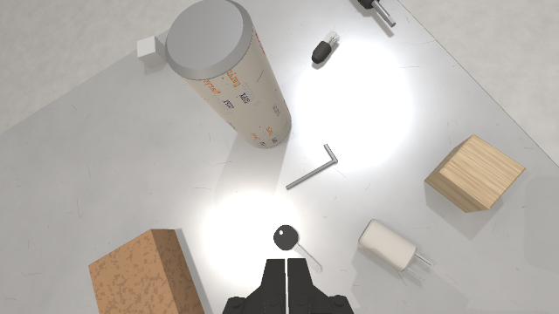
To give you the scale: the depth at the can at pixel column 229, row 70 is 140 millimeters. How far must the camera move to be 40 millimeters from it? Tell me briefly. It works out to 100 millimeters.
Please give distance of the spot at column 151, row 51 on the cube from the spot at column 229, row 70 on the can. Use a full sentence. Taking depth into account, the spot at column 151, row 51 on the cube and the spot at column 229, row 70 on the can are 210 millimeters apart.
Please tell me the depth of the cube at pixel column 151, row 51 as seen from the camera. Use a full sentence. The cube at pixel column 151, row 51 is at a depth of 298 millimeters.
